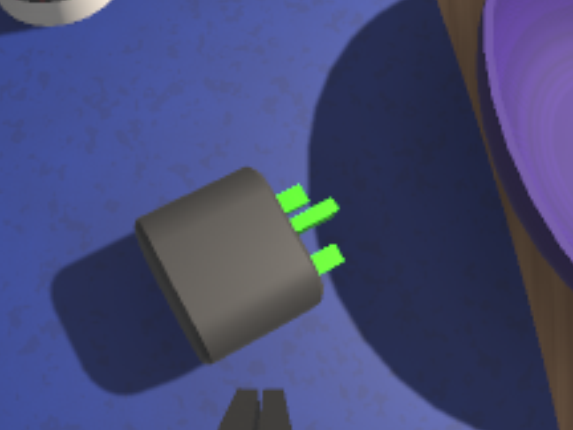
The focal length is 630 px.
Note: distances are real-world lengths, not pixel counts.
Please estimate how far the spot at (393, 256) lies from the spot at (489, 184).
5 cm
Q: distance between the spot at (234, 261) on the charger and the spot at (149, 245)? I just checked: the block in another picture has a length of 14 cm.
2 cm
